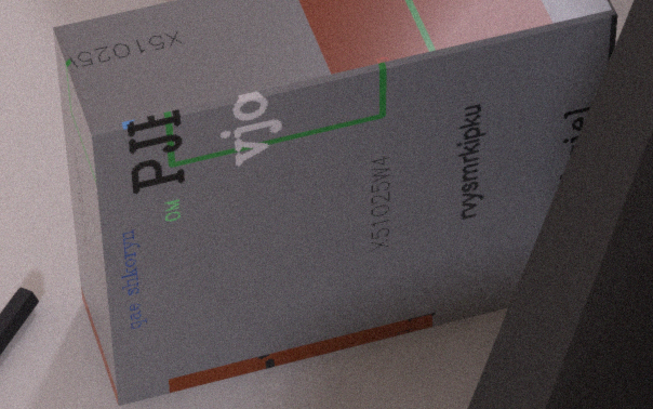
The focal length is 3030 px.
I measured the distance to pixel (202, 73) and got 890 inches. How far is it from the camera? About 20 inches, going by the photo. Is 890 inches a typo?
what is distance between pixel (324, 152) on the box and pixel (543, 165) 1.7 inches
